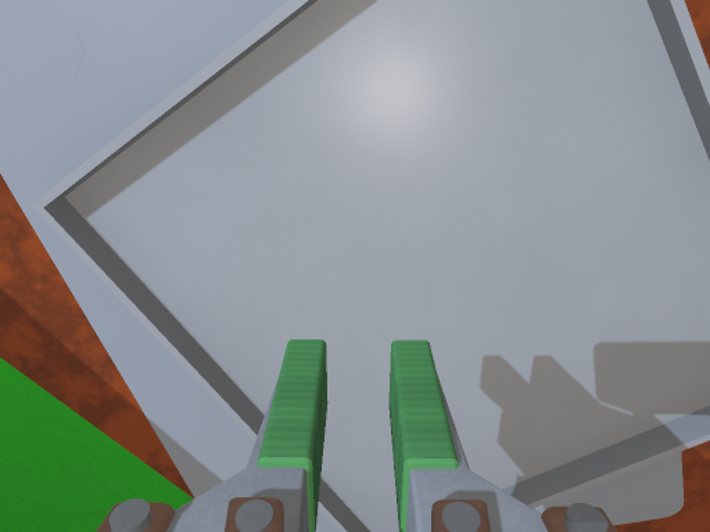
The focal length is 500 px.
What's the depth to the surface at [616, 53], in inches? 6.7
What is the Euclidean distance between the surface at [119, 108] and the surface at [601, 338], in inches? 8.6
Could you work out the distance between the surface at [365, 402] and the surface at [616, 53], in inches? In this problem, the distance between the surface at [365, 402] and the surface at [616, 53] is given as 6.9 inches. 6.9
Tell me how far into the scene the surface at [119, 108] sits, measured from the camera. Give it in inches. 7.4
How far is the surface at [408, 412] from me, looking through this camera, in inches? 3.2
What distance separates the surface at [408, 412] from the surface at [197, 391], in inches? 7.4
